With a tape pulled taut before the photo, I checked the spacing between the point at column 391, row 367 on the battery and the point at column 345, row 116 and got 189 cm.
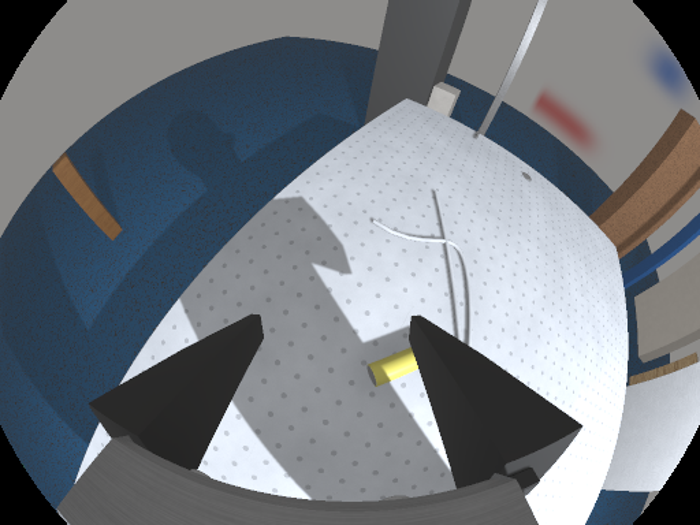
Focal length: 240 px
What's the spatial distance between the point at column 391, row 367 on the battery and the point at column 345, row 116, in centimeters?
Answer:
189
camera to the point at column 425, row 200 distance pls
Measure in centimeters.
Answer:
26.3
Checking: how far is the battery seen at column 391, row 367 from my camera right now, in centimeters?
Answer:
15.6
